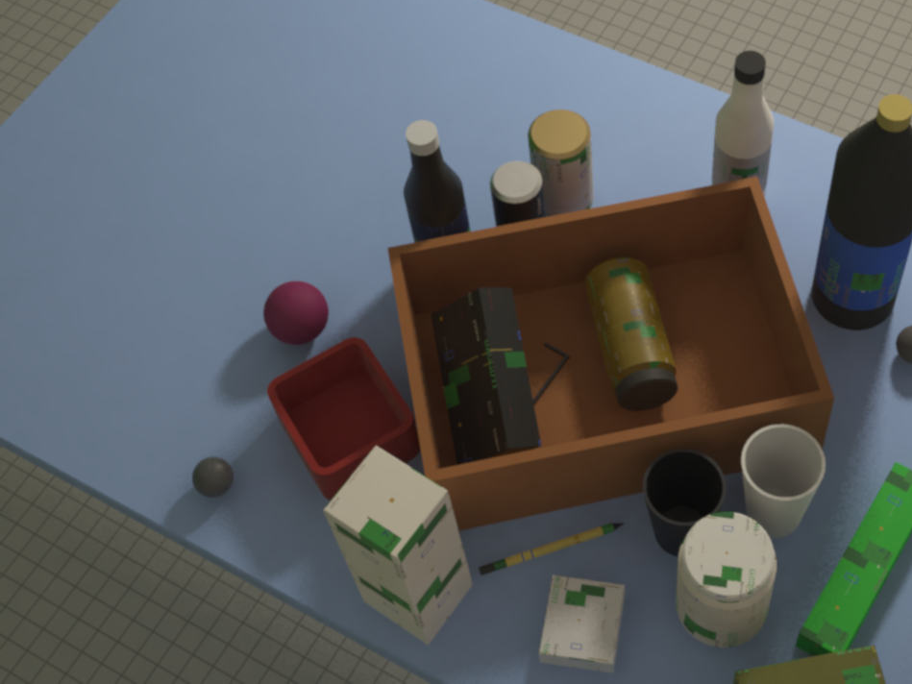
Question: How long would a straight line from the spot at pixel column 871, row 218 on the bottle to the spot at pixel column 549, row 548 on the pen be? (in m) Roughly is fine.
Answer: 0.43m

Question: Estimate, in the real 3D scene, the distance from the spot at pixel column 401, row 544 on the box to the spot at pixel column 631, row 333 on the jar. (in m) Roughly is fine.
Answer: 0.37m

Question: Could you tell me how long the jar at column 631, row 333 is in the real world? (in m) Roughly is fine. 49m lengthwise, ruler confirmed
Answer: About 0.16m, going by the photo. Is 49m a typo?

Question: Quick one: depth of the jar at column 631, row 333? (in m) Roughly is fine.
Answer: 1.44m

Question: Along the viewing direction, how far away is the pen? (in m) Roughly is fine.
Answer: 1.39m

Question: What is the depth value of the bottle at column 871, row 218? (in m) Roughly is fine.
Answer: 1.35m

